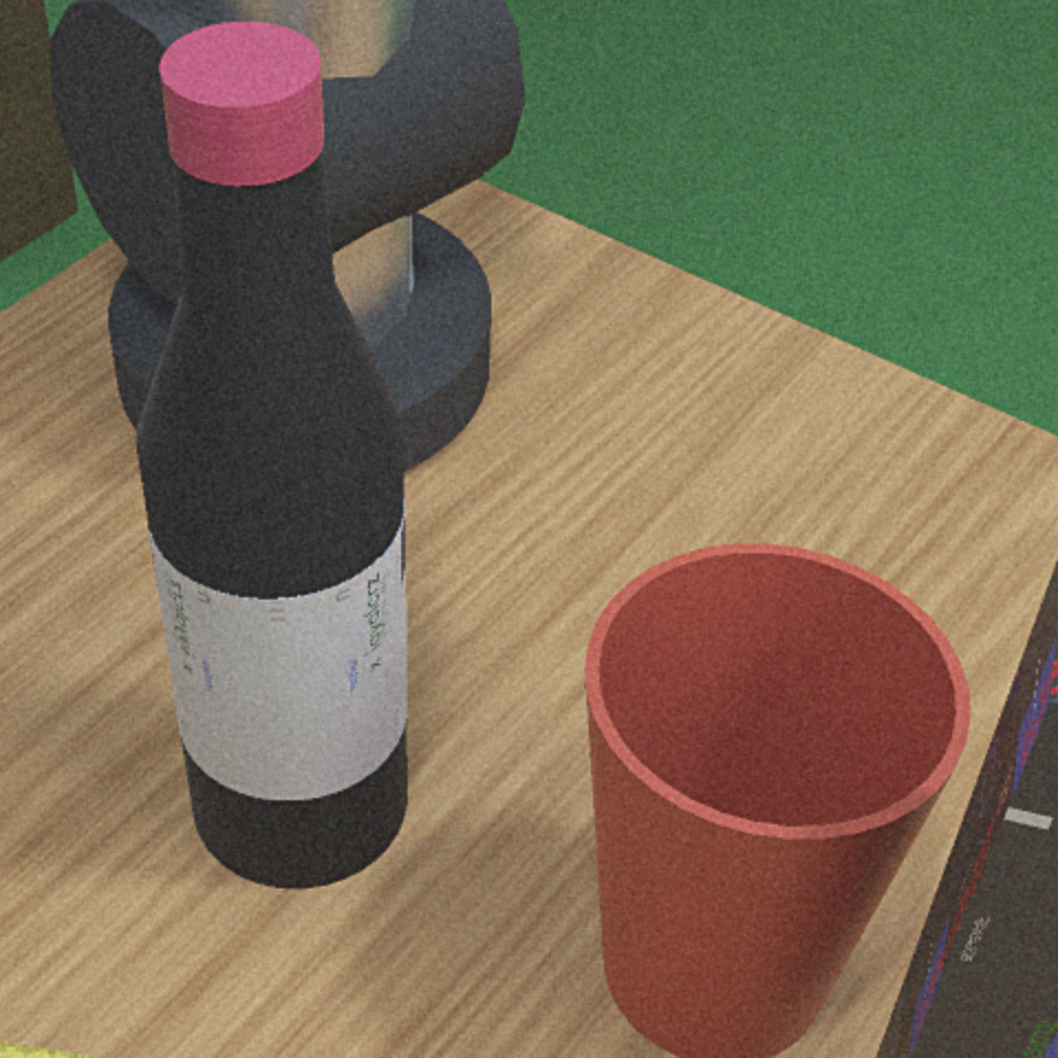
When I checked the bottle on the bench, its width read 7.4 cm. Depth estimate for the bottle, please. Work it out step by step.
True size = 7.4 cm (from the question)
Edge pixels: (140, 460), (402, 450)
Size in pixels = sqrt((402 - 140)^2 + (460 - 450)^2) = 262 px
Focal length ≈ 1810 px
Depth = focal length * true size / size in pixels = 1810 * 7.4 / 262 = 51.1 cm
